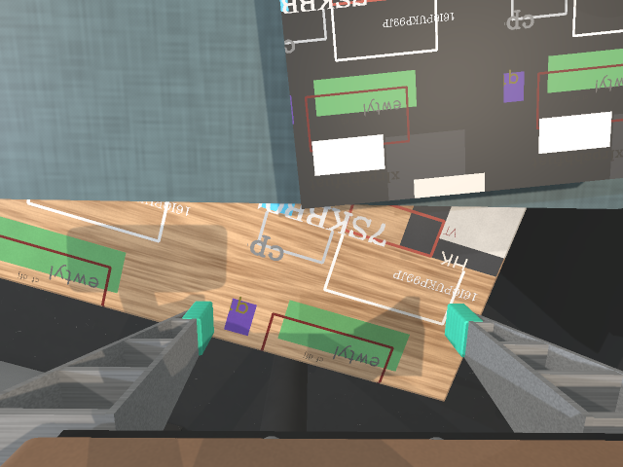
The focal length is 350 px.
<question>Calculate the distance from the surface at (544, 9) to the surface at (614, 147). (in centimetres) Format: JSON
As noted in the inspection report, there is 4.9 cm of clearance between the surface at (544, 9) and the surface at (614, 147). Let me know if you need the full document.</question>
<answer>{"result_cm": 4.9}</answer>
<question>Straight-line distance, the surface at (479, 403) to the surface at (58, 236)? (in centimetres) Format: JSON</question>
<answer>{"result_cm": 115.4}</answer>
